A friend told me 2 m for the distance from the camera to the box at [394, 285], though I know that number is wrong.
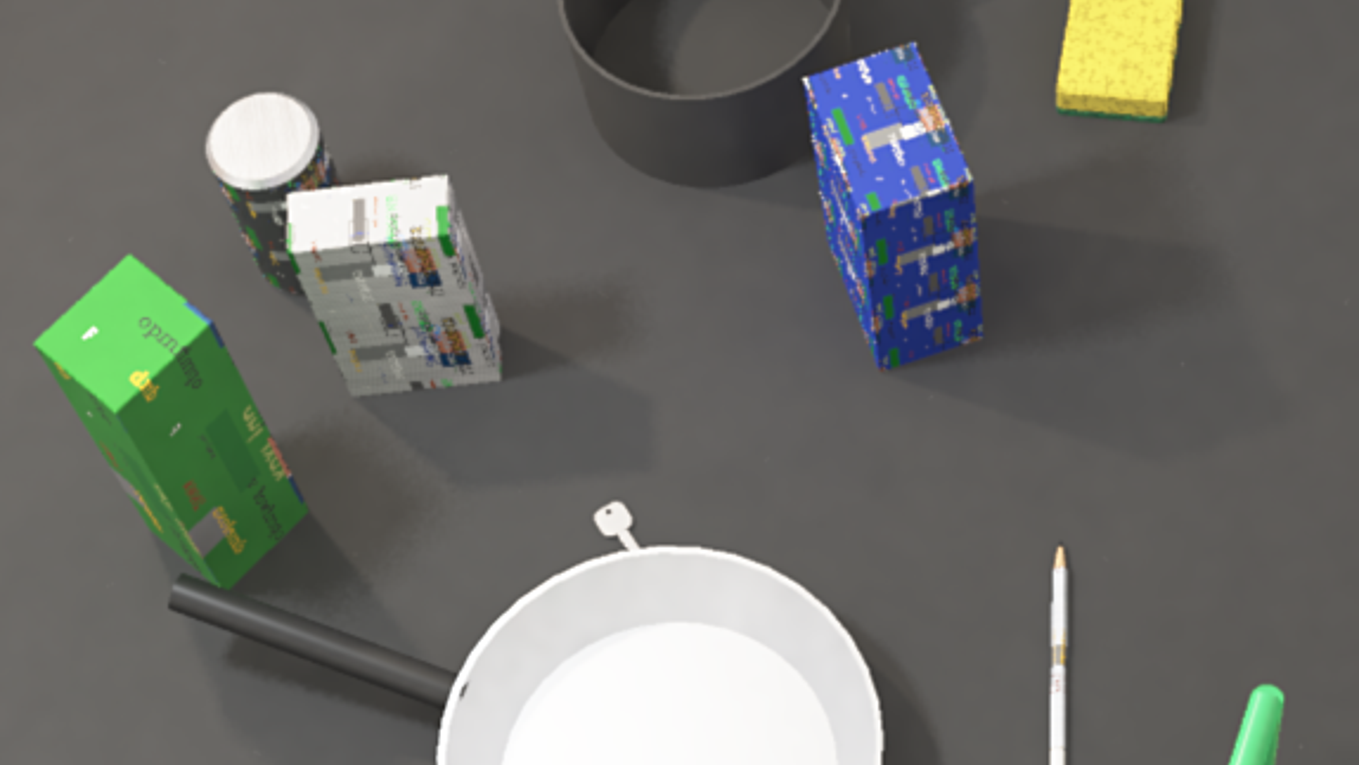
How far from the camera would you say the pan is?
About 1.65 m.

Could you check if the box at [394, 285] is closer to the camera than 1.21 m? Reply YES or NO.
NO.

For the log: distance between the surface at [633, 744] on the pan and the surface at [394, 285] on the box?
About 0.29 m.

